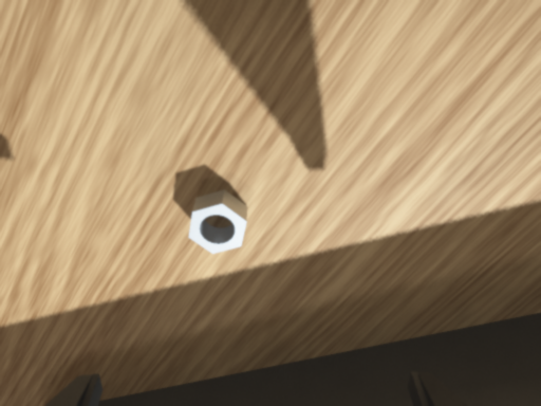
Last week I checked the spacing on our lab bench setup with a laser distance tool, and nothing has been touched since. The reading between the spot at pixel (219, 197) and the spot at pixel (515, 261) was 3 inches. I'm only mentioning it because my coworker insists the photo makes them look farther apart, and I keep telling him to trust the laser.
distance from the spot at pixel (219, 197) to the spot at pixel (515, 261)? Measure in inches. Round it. Based on your figure, 3 inches.
